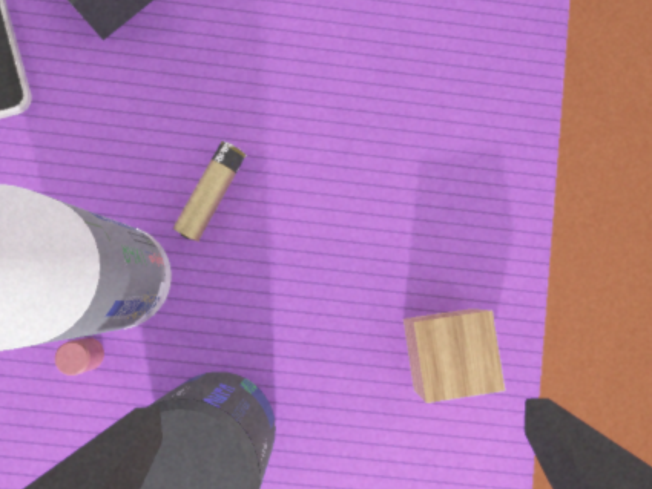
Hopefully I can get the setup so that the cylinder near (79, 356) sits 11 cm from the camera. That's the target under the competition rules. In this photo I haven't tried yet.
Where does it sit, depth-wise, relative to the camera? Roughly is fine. about 37 cm
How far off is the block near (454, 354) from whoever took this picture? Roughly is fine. about 35 cm
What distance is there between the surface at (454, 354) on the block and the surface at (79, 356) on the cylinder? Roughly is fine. about 22 cm
